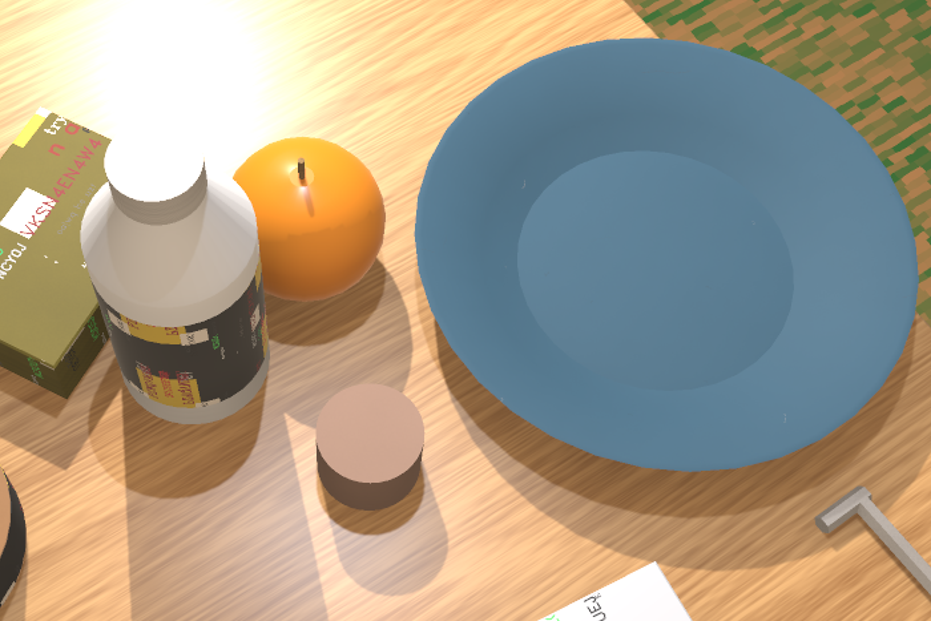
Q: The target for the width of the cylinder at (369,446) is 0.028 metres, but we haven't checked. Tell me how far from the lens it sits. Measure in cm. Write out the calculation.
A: Real span ≈ 3.8 cm
Edge pixels: (317, 446), (422, 446)
Span in the image = 422 − 317 = 105 px
Focal length ≈ 1370 px
Depth = focal length × real span / span in the image = 1370 × 3.8 / 105 = 49.6 cm
